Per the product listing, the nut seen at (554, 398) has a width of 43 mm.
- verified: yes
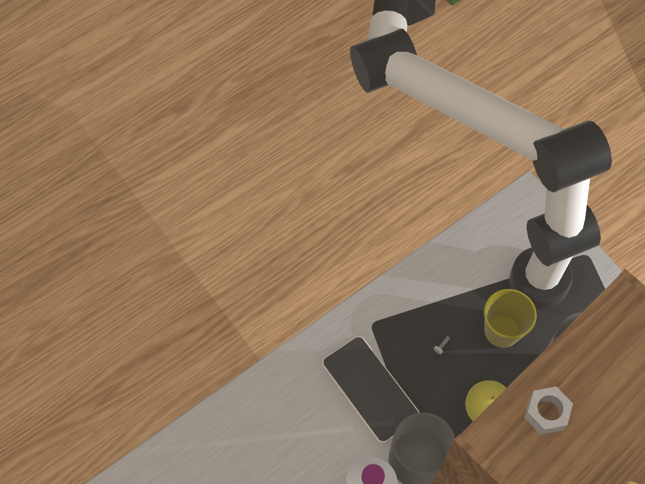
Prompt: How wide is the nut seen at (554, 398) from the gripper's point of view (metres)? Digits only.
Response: 0.043

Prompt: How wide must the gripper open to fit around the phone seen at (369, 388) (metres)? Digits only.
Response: 0.075

